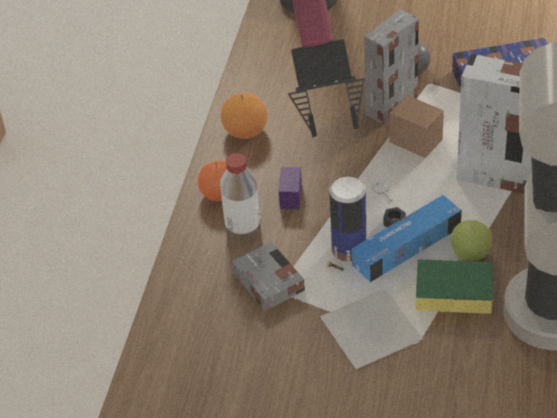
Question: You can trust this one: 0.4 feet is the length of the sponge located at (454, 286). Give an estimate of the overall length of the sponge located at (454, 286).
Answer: 0.4 feet

